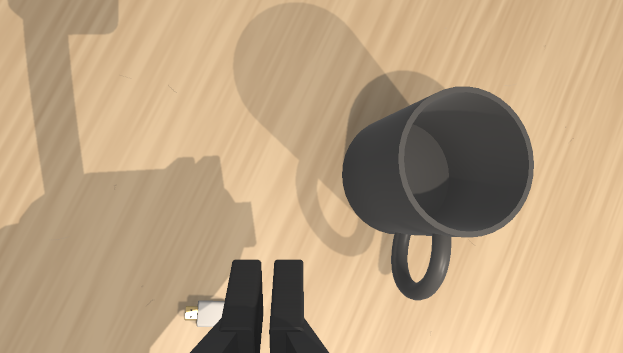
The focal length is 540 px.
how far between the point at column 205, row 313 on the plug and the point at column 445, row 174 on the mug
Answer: 17.8 centimeters
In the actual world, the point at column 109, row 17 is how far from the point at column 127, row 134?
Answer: 6.9 centimeters
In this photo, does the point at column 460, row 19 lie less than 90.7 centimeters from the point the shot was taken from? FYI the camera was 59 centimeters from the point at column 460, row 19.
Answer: Yes
